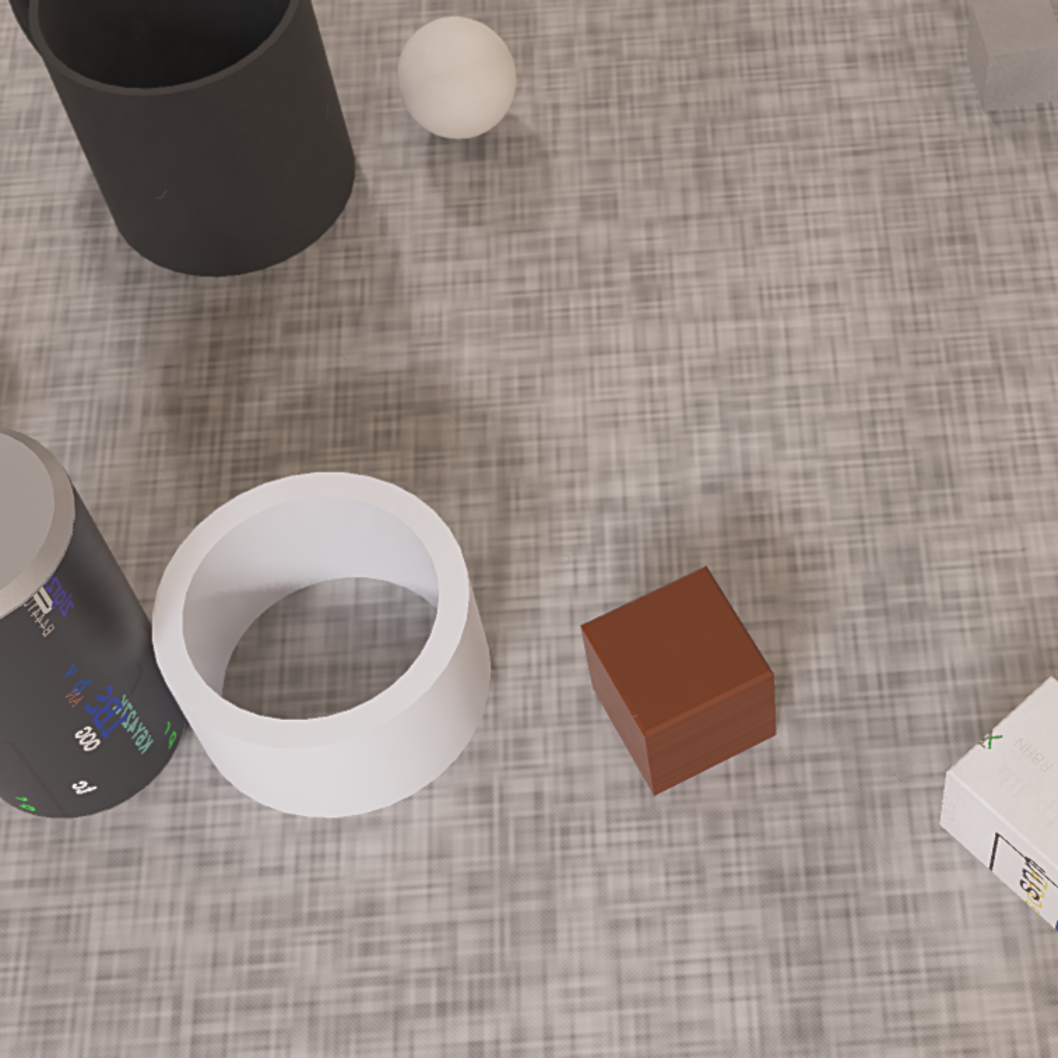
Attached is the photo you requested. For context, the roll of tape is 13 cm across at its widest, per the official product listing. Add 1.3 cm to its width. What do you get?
14.3 cm
